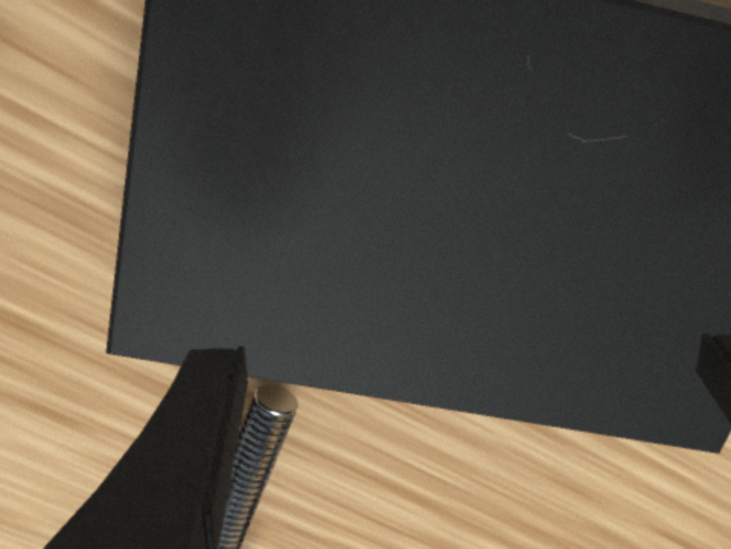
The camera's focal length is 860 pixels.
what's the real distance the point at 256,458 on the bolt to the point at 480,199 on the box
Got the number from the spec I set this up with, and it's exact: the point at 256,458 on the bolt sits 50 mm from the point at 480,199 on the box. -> 50 mm
